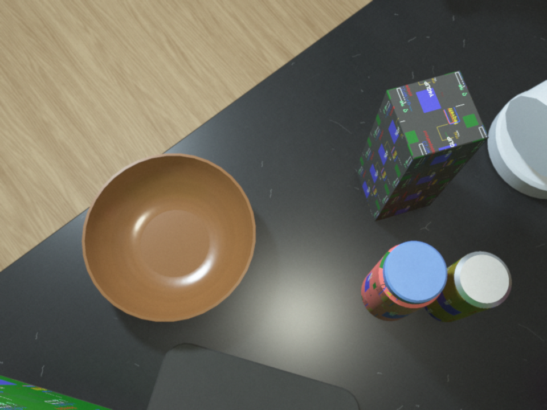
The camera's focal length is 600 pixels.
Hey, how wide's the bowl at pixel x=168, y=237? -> roughly 188 mm
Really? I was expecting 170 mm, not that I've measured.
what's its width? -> roughly 188 mm
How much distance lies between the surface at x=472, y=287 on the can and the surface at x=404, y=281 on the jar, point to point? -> roughly 64 mm
